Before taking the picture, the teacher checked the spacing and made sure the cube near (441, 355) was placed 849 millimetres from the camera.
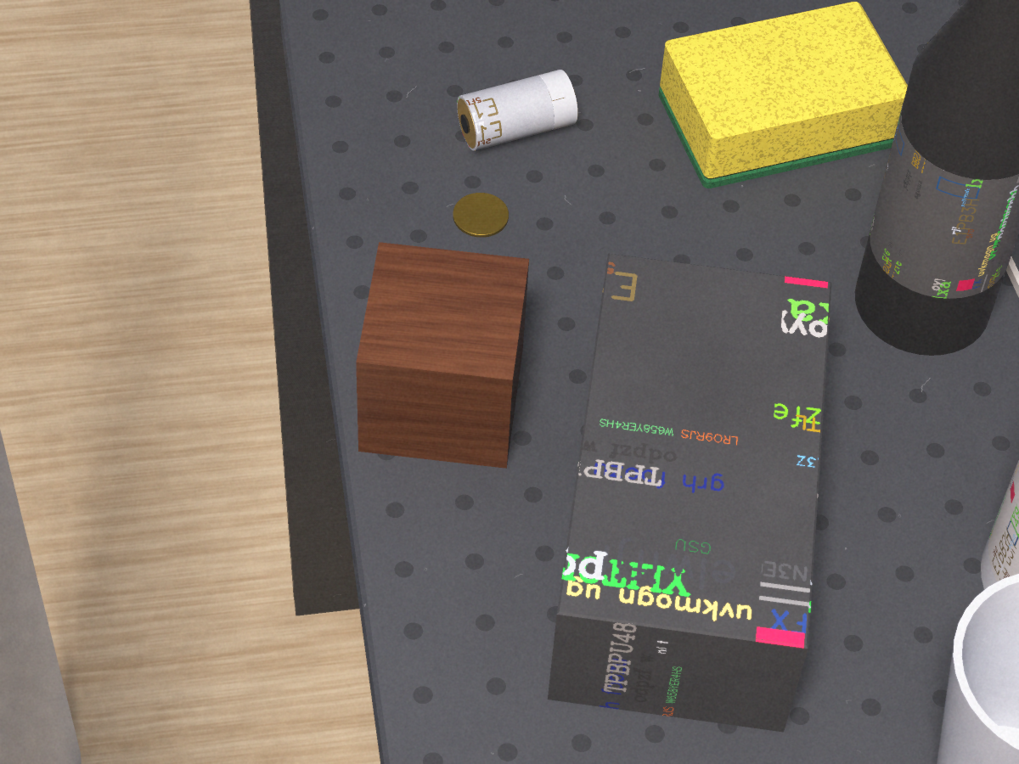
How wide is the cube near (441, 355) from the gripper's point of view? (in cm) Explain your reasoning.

Distance ~ 84.9 cm (your figure)
Edges: (359, 345), (520, 363)
Span in the image = sqrt((520 - 359)**2 + (363 - 345)**2) = 162 px
Focal length ~ 2270 px
Actual span = distance * span in the image / focal length = 84.9 * 162 / 2270 = 6.1 cm
